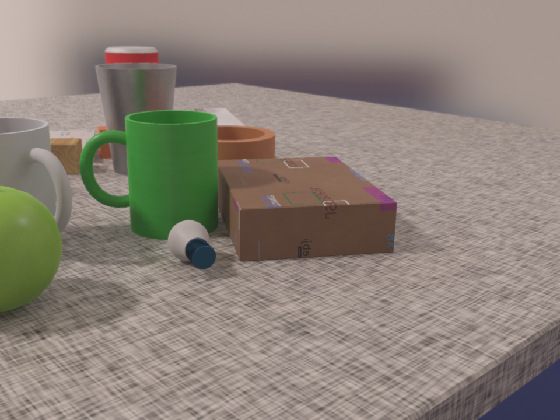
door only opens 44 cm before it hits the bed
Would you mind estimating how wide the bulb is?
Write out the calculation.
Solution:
Depth ≈ 44.2 cm
Edges: (185, 261), (202, 225)
Apparent size = √((202 - 185)² + (261 - 225)²) = 40 px
Focal length ≈ 650 px
Real size = depth · apparent size / focal length = 44.2 · 40 / 650 = 2.7 cm
